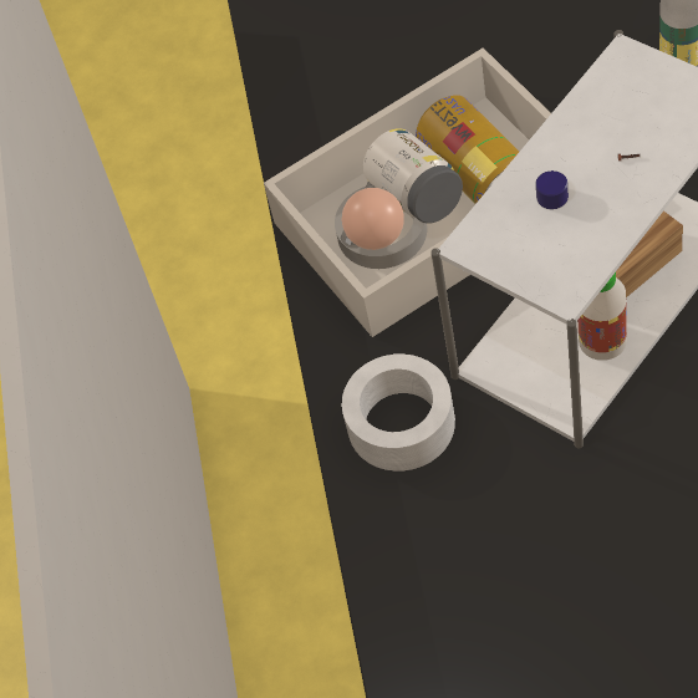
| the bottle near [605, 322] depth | 191cm. |
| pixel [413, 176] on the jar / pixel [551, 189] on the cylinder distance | 25cm. |
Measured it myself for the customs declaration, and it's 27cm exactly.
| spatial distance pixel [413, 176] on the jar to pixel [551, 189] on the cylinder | 27cm. |
